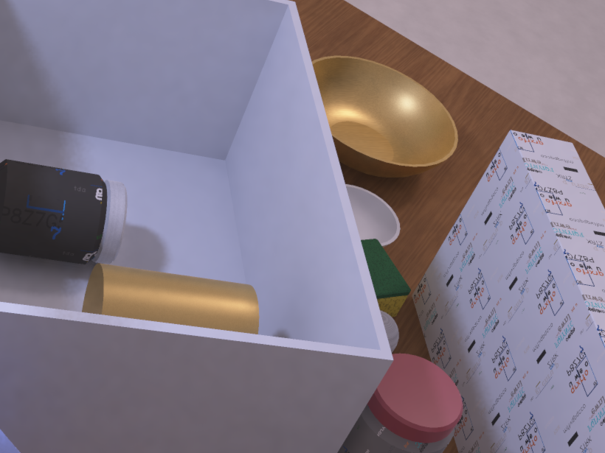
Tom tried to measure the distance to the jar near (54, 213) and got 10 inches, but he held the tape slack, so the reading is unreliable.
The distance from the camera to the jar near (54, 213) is 33 inches.
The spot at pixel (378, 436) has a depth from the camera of 29 inches.
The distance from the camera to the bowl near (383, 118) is 47 inches.
